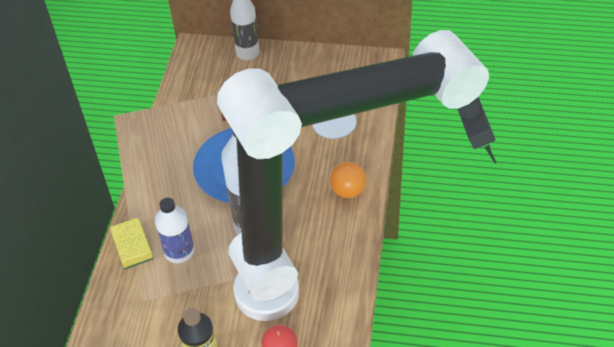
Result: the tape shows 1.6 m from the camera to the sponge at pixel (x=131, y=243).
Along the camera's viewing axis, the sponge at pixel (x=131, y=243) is 1.6 m out.
